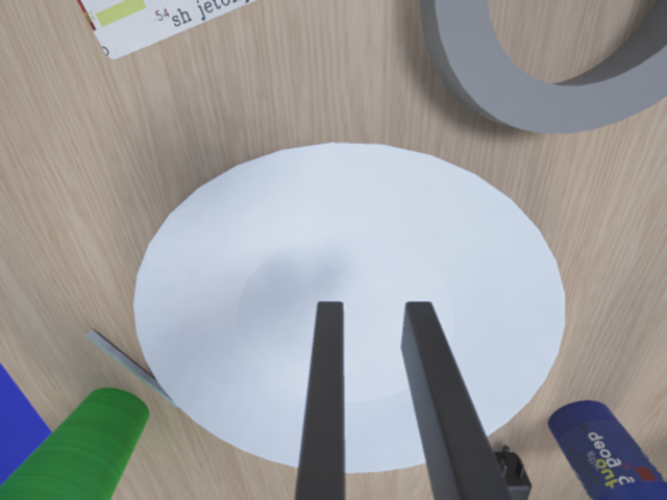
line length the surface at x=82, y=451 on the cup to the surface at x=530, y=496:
0.359 metres
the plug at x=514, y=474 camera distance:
0.246 metres
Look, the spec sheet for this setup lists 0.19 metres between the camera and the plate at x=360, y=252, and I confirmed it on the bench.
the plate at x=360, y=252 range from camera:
0.19 metres
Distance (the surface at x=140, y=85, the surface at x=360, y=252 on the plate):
0.14 metres
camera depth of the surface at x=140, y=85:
0.157 metres
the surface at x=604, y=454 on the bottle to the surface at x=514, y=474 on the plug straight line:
0.075 metres
